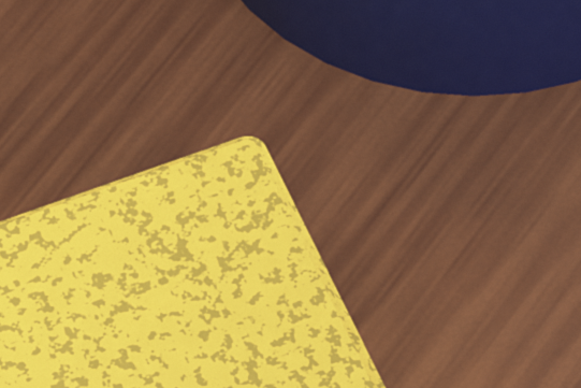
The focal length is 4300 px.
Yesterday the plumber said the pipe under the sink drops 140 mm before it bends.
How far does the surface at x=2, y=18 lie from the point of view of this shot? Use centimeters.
73.5
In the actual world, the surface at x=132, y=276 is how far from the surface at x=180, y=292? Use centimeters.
0.8
